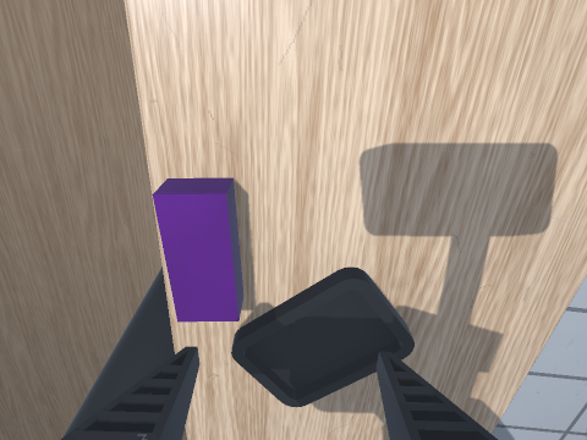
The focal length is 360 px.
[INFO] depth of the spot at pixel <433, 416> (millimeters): 110
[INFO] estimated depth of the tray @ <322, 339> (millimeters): 215
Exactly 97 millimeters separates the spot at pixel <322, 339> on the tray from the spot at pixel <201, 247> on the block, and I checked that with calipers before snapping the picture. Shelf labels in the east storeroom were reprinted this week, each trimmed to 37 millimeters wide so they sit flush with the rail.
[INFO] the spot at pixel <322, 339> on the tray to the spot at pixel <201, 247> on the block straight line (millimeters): 97
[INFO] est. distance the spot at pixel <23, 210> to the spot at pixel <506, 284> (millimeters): 1211
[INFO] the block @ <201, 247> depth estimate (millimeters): 165
